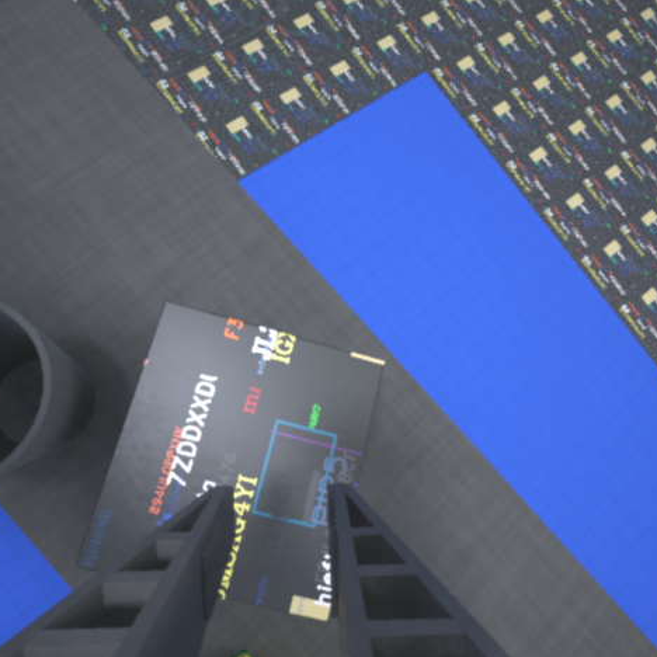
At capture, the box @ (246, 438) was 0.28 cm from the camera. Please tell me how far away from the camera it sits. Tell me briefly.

I think there's been a mix-up: it looks like 22.5 cm, not 0.28 cm.

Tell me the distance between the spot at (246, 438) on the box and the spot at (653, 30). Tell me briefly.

About 224.7 cm, straight-line.

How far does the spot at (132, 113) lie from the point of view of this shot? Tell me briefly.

34.1 cm, roughly.

